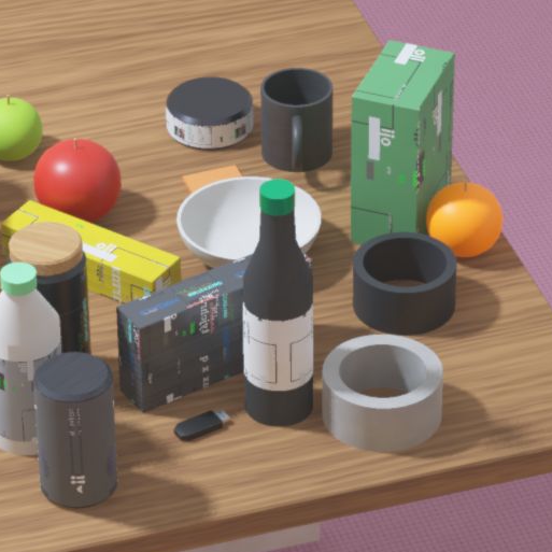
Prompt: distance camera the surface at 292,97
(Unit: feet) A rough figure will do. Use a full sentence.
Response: The surface at 292,97 has a depth from the camera of 11 ft.

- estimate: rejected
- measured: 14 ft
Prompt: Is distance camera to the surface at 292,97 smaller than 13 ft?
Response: No.

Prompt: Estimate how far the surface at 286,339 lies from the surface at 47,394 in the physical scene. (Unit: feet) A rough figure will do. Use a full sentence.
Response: The straight-line distance between the surface at 47,394 and the surface at 286,339 is 1 ft.

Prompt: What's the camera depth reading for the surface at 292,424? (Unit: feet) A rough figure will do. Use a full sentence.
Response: In camera coordinates, the surface at 292,424 has a depth of 13 ft.

